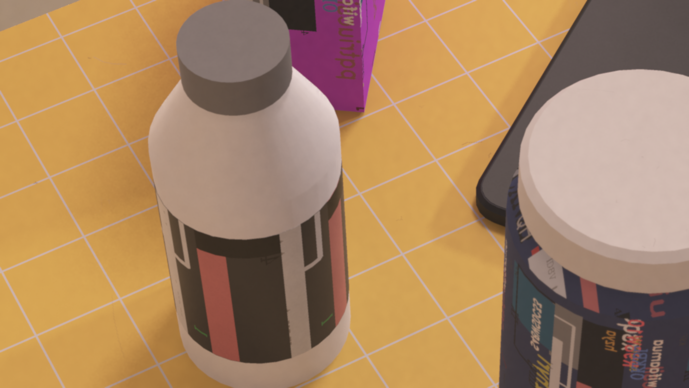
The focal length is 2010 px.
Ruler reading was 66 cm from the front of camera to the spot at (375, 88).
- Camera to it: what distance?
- 66 cm.
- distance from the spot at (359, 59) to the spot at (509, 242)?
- 18 cm.
